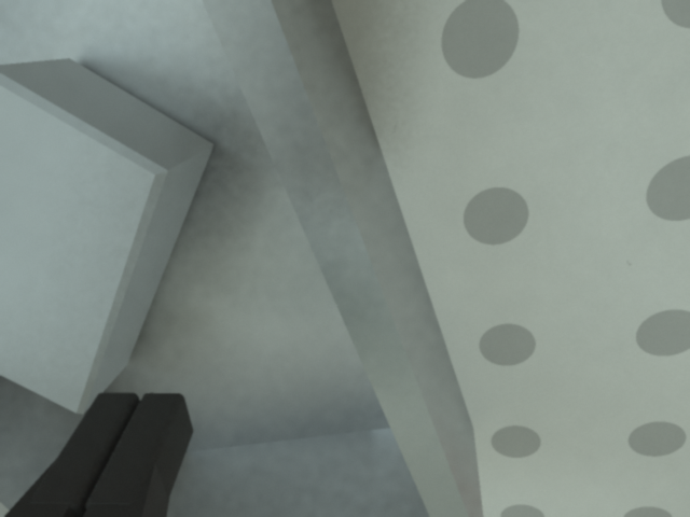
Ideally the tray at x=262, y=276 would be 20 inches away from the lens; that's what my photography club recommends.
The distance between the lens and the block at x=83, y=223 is 3 inches.
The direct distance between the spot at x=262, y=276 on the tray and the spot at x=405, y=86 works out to 2 inches.
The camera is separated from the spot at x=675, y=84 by 3 inches.
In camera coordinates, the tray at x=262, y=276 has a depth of 4 inches.
